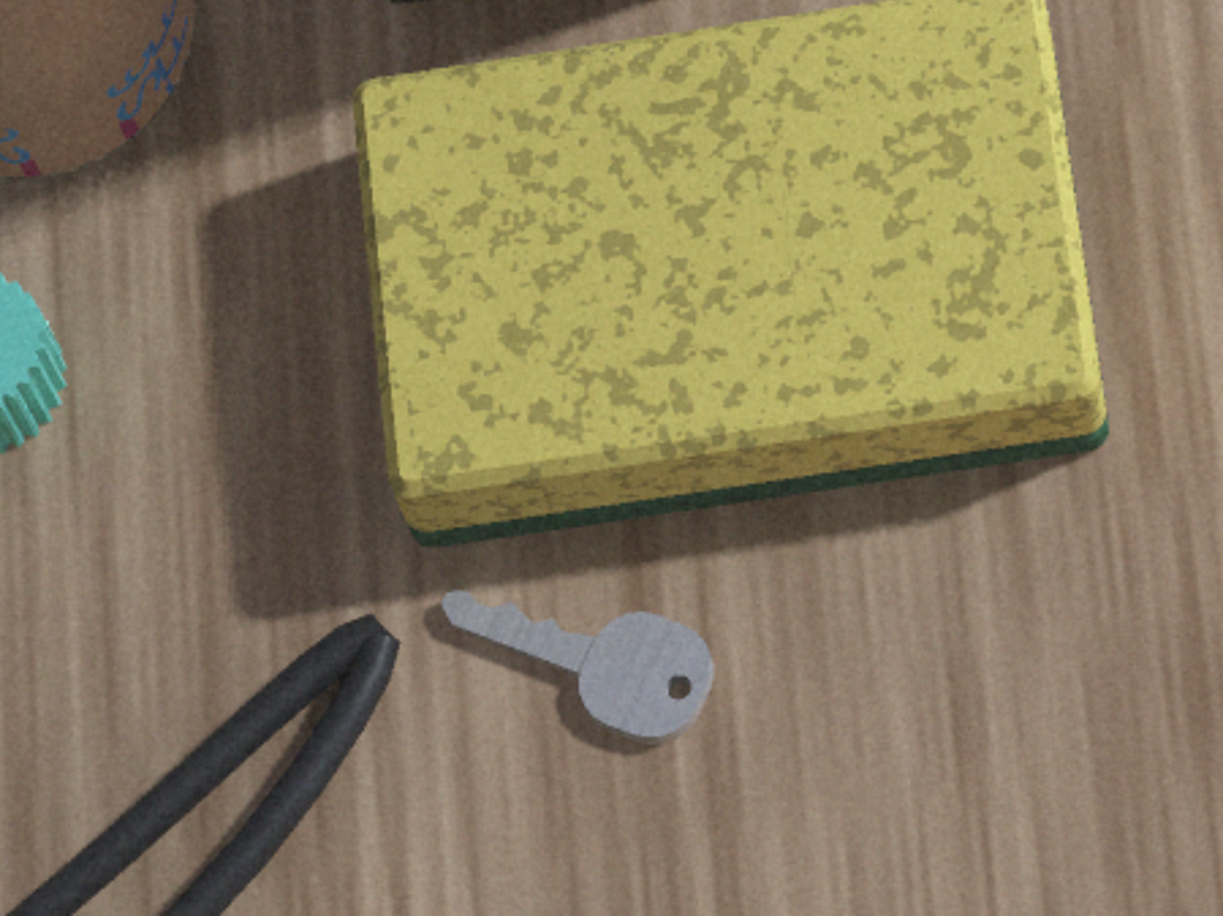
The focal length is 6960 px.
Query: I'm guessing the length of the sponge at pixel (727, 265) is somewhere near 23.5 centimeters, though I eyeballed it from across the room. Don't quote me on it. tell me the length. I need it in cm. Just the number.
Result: 11
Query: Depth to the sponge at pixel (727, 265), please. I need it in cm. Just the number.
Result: 107.3
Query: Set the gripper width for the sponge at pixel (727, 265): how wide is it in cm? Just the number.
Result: 7.4
